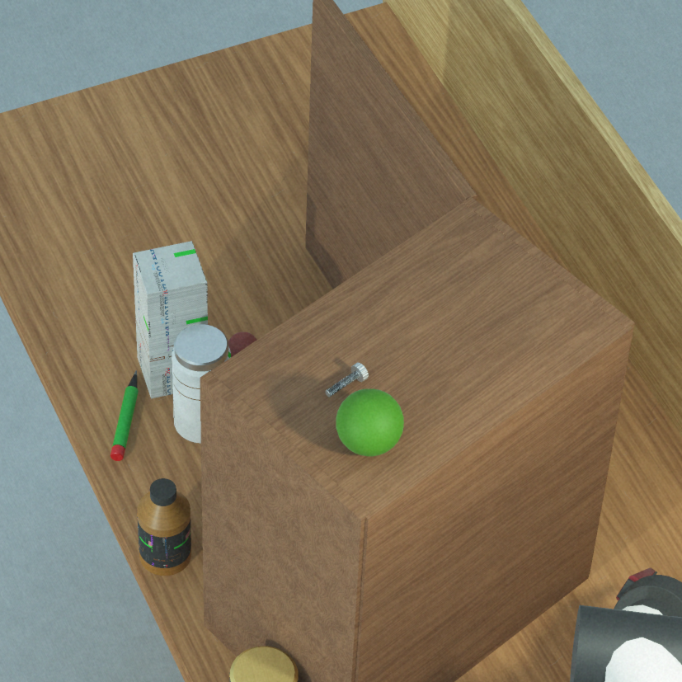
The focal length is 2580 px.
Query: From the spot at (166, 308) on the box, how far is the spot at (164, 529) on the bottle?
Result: Straight line: 0.28 metres.
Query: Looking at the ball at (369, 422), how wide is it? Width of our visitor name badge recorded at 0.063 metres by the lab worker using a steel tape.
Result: Something like 0.07 metres.
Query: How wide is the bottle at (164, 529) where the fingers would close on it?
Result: Roughly 0.06 metres.
